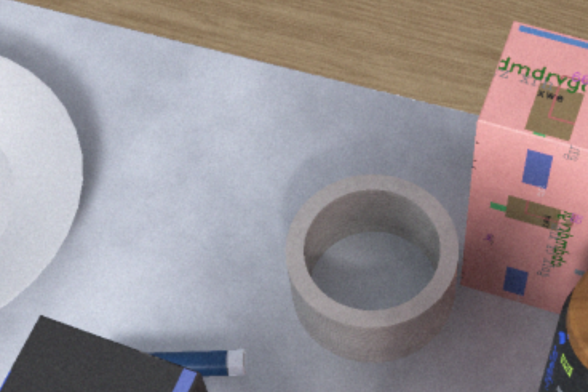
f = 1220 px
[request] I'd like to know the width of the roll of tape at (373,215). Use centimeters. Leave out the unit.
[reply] 9.2
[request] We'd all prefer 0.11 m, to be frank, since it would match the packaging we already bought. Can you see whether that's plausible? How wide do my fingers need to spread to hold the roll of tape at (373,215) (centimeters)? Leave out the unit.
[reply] 9.2
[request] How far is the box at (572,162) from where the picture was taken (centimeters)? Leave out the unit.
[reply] 57.4
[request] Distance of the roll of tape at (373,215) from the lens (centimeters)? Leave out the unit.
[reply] 71.9
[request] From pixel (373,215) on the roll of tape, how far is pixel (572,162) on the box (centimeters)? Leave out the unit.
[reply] 17.5
